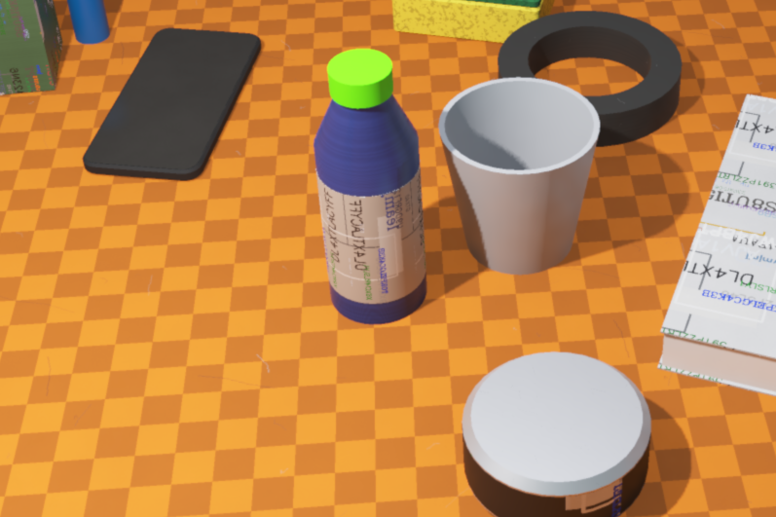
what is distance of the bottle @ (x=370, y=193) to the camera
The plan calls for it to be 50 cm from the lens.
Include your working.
True size ≈ 4.9 cm
Edge pixels: (318, 190), (420, 183)
Size in the image = √((420 − 318)² + (190 − 183)²) = 102 px
Focal length ≈ 1460 px
Distance from the camera = focal length × true size ÷ size in the image = 1460 × 4.9 ÷ 102 = 70.1 cm
